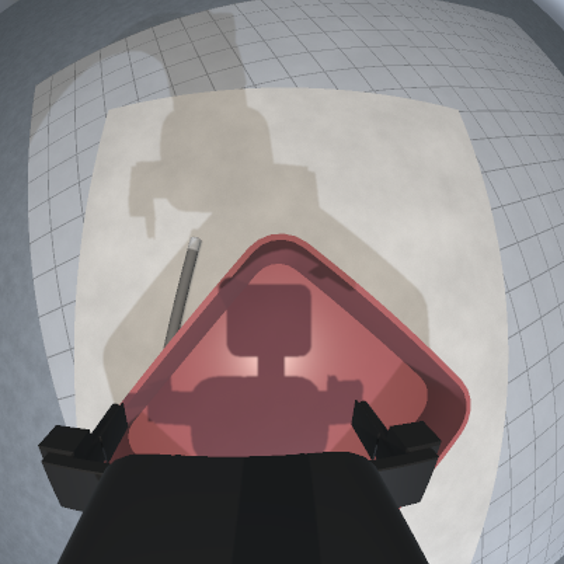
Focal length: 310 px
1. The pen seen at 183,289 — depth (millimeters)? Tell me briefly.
Approximately 229 millimeters.
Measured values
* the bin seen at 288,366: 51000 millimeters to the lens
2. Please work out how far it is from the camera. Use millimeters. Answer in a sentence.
I think there's been a mix-up: it looks like 227 millimeters, not 51000 millimeters.
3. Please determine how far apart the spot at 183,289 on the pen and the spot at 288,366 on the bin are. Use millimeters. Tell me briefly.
101 millimeters or so.
